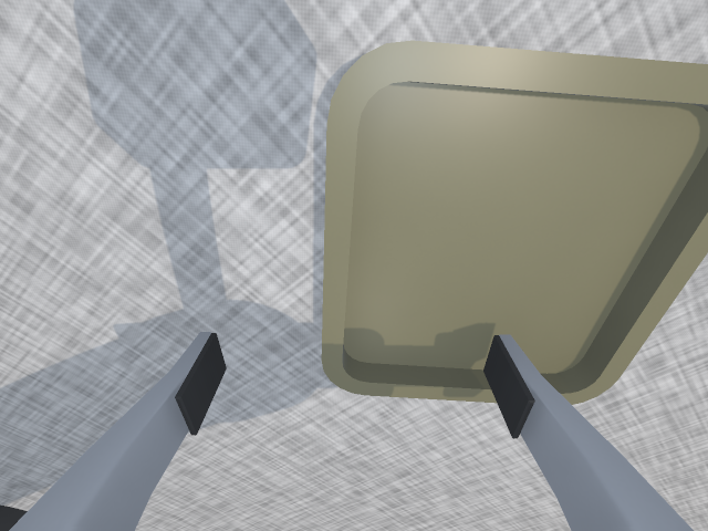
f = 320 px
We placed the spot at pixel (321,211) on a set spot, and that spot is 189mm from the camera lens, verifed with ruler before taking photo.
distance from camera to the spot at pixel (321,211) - 189mm
